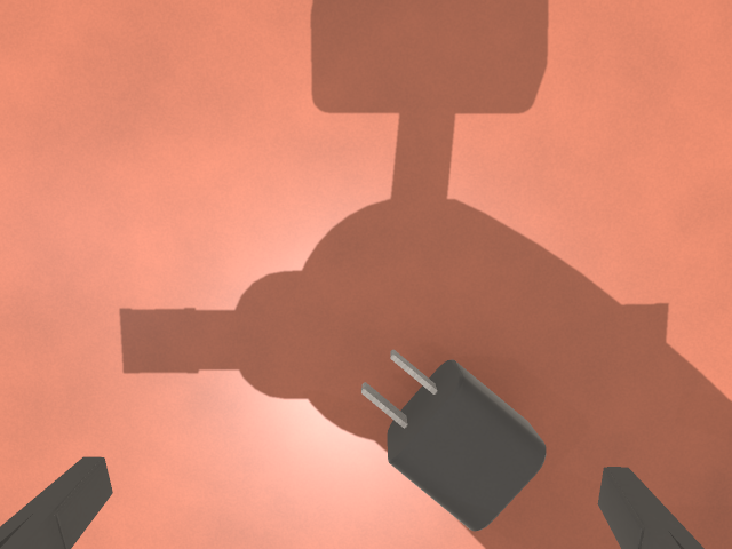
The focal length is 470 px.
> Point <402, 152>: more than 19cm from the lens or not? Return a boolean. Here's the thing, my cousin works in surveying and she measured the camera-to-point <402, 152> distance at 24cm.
true
